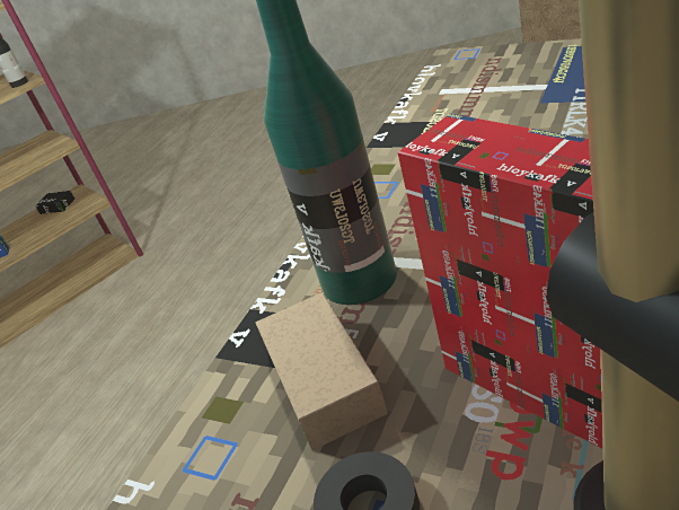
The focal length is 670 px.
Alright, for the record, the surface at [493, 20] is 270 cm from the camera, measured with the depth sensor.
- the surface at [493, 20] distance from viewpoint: 270 cm
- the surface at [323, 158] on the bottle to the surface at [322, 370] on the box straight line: 16.8 cm
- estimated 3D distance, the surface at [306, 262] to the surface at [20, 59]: 263.4 cm
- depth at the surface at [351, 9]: 268.4 cm
